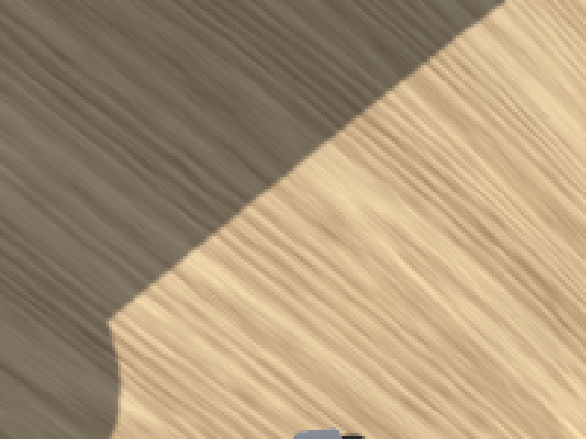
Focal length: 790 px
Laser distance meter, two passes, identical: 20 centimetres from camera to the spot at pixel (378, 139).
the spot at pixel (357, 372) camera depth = 19.7 centimetres
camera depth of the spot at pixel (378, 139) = 20 centimetres
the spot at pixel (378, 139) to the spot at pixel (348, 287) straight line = 3.7 centimetres
